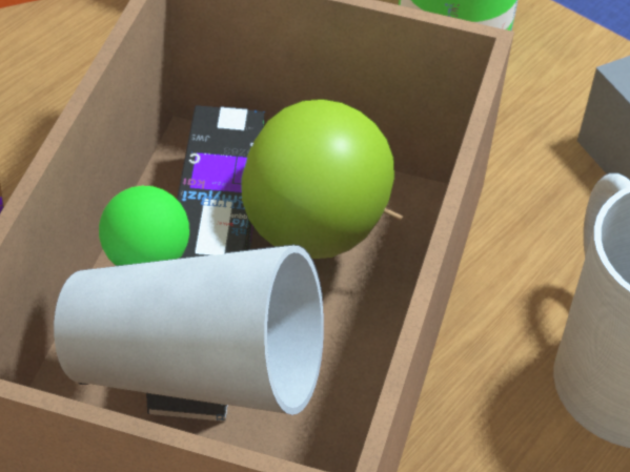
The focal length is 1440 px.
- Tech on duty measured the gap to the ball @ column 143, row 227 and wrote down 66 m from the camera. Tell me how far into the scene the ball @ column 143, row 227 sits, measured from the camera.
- 66 m can't be right. It looks like about 66.5 cm.
